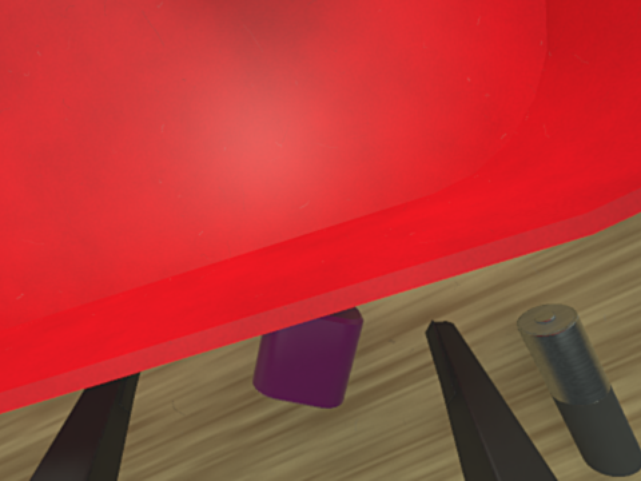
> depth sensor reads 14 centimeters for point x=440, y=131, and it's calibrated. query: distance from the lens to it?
14 centimeters
